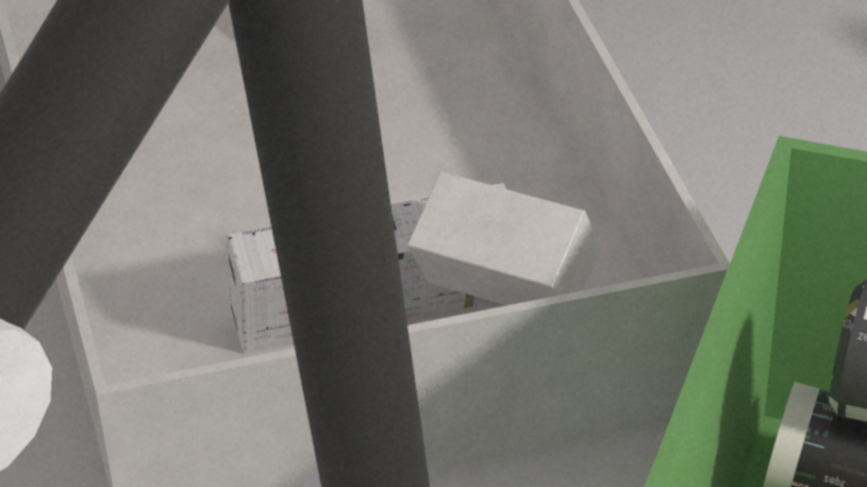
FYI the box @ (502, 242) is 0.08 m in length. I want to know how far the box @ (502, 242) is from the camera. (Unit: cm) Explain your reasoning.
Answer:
Real size = 8.0 cm (your figure)
Edges: (417, 222), (591, 270)
Size in the image = sqrt((591 - 417)^2 + (270 - 222)^2) = 180 px
Focal length ≈ 2330 px
Depth = focal length * real size / size in the image = 2330 * 8.0 / 180 = 103.6 cm
